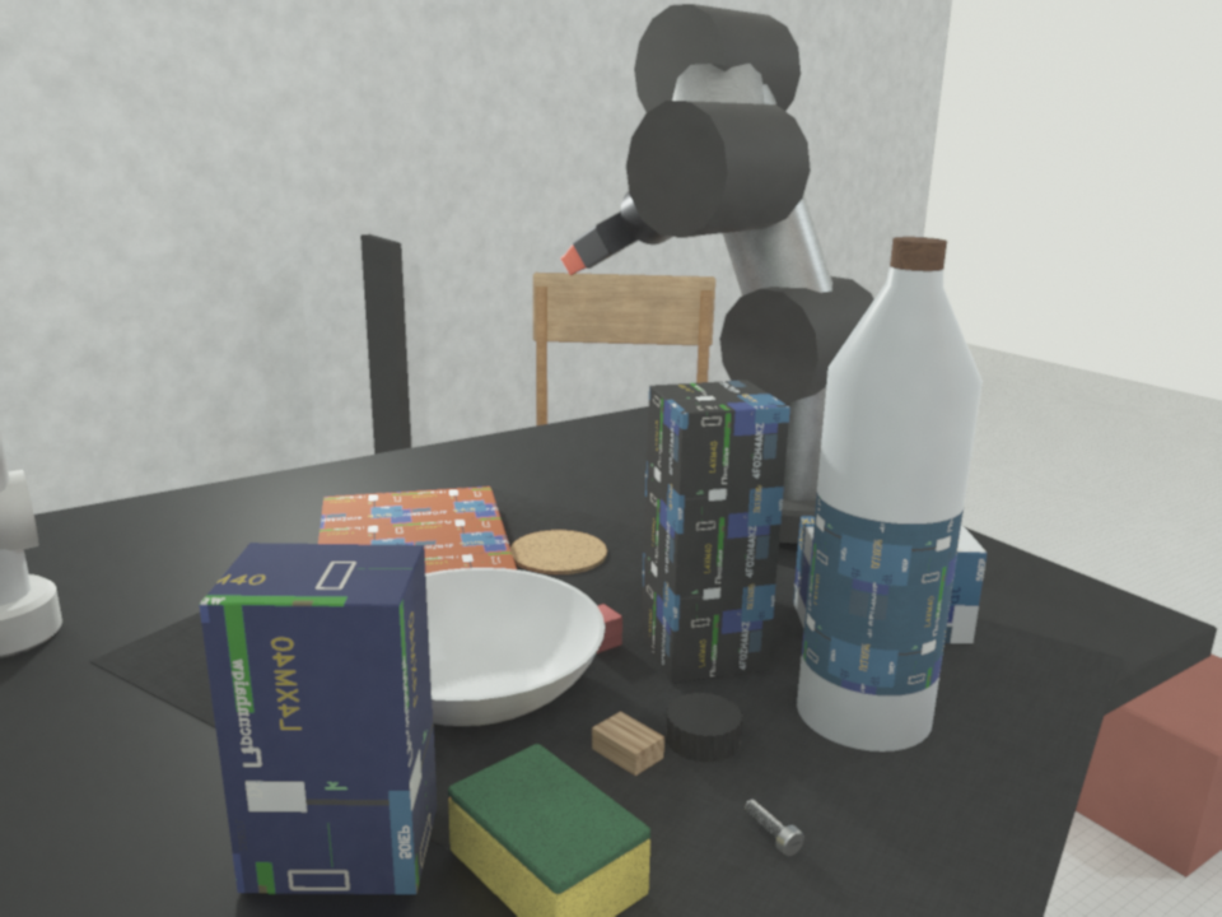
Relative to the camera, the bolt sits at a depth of 52.3 centimeters.
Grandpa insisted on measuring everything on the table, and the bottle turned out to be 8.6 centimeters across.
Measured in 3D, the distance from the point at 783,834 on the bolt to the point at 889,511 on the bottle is 19.3 centimeters.
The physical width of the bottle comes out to 8.6 centimeters.
